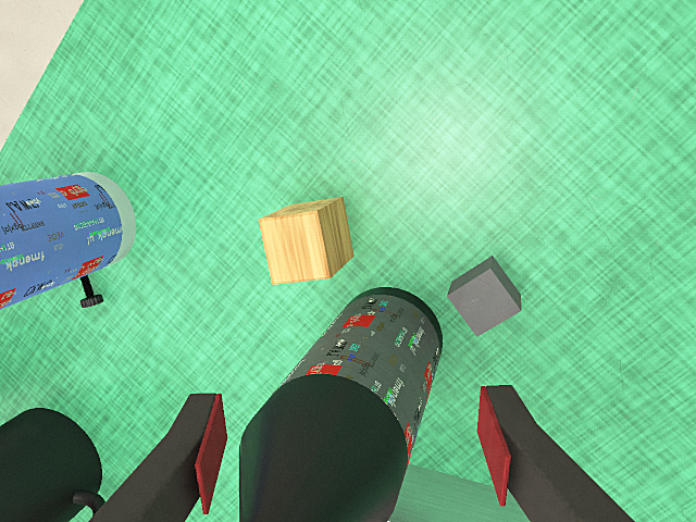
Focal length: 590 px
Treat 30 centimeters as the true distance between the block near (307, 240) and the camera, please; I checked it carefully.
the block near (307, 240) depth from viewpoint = 30 centimeters
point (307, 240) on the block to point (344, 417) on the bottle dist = 11.2 centimeters
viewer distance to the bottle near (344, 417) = 21.2 centimeters
